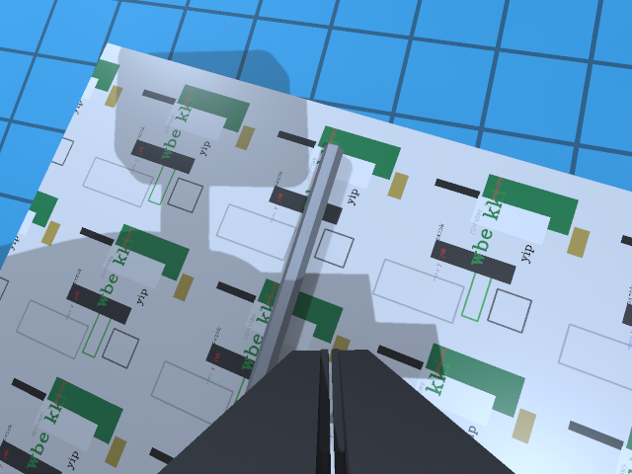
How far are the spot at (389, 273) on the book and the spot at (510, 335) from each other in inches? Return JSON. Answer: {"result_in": 1.5}
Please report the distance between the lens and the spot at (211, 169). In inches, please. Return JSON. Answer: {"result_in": 5.1}
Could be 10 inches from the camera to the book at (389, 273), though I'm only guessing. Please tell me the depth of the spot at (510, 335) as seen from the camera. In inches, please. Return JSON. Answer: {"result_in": 4.3}
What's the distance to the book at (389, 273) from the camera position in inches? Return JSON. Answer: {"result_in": 4.6}
